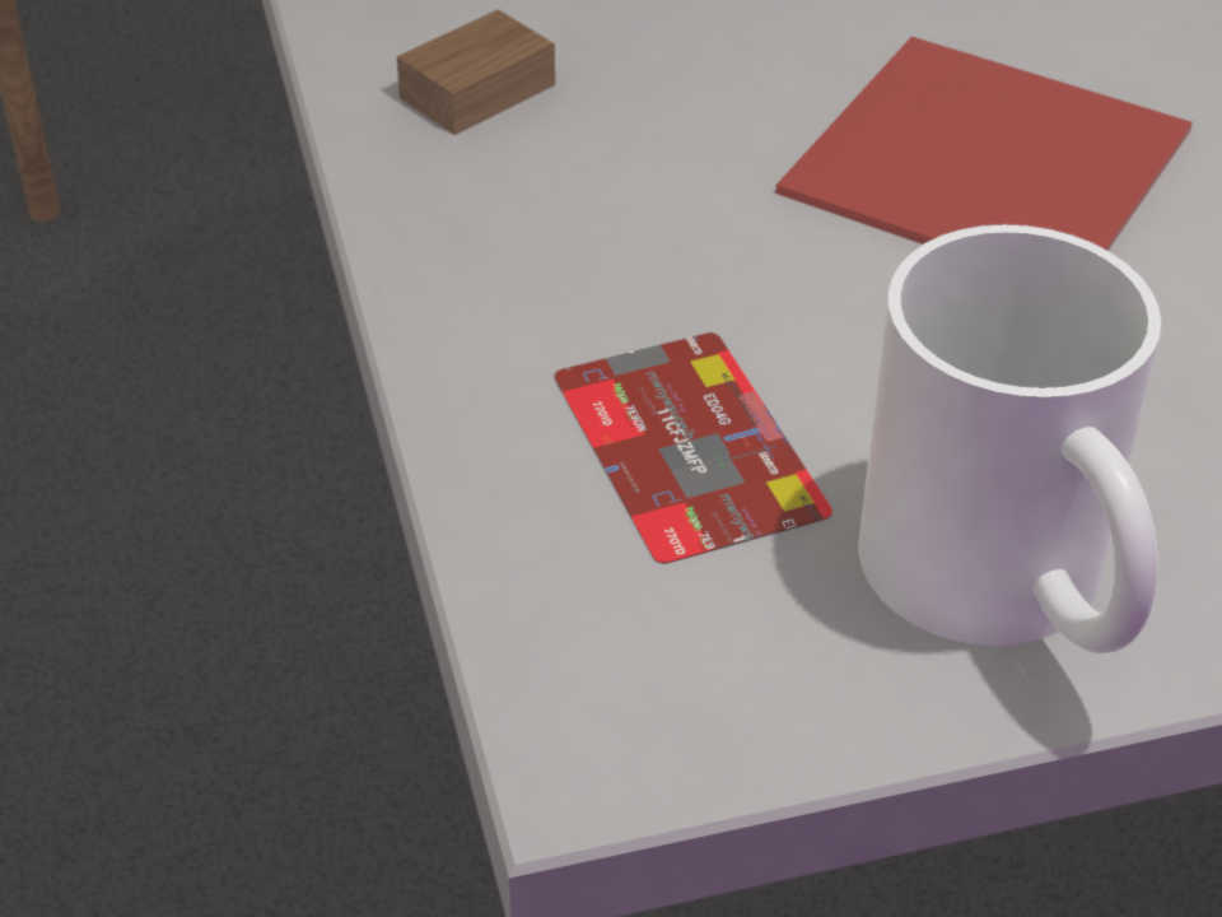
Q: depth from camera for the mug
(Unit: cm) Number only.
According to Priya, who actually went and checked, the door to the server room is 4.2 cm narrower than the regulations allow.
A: 50.5
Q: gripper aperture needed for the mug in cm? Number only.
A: 6.5
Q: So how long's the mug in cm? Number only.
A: 10.9
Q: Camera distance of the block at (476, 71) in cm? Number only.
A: 71.8
